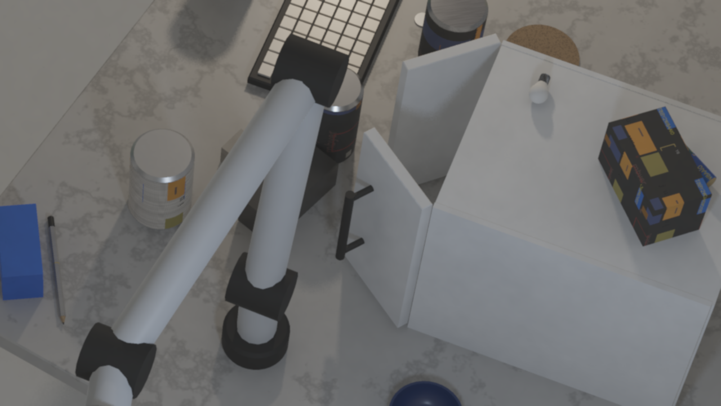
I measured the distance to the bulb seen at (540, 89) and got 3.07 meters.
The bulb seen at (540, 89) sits 3.07 meters from the camera.
